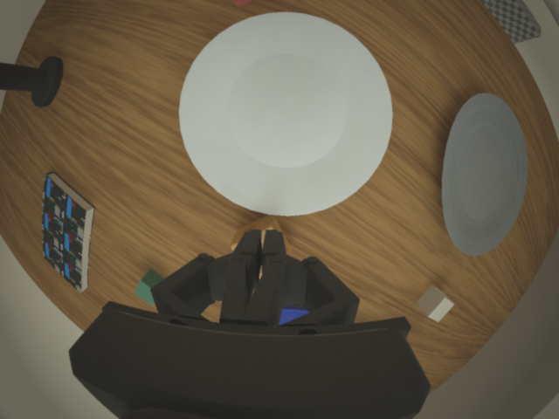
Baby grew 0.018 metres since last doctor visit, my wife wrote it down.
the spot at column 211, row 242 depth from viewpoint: 0.25 metres
